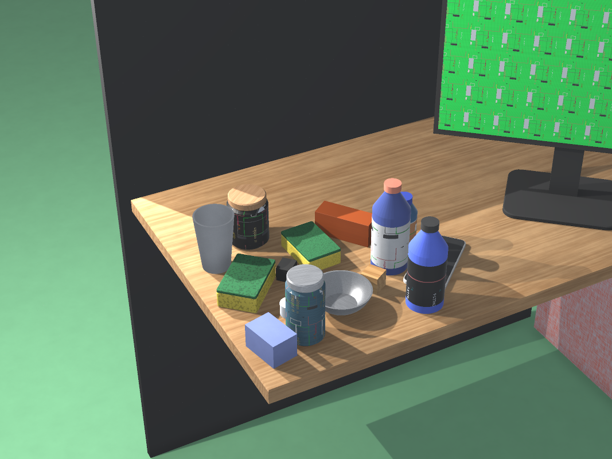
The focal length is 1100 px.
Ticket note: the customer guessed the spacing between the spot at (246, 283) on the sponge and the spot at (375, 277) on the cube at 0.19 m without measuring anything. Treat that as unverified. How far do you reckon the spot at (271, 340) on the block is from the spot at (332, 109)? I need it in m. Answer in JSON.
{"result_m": 0.75}
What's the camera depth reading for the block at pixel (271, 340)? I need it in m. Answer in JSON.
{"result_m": 1.74}
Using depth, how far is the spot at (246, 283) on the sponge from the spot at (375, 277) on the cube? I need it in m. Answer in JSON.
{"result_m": 0.22}
